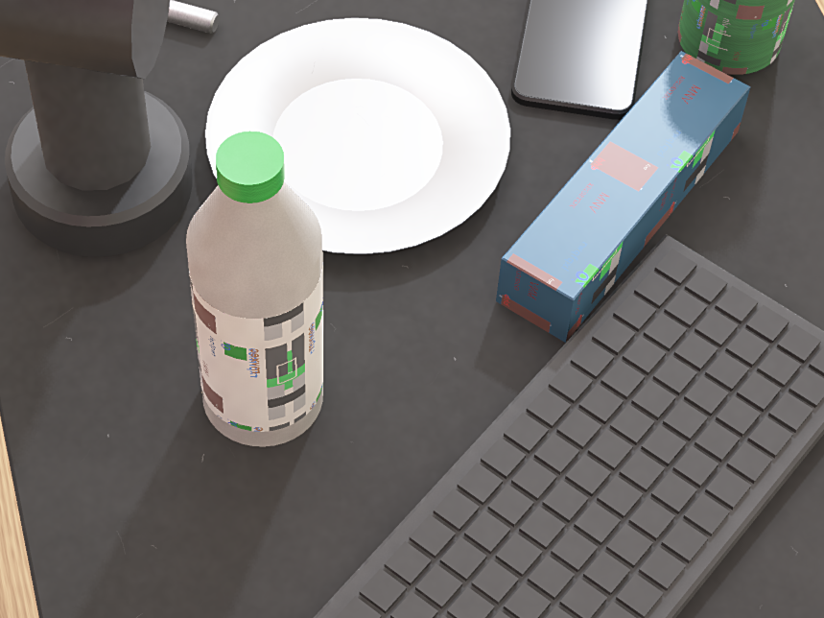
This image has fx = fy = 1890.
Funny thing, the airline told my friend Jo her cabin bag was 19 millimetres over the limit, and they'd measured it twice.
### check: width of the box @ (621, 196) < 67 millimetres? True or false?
true

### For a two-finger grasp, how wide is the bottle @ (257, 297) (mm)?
61 millimetres

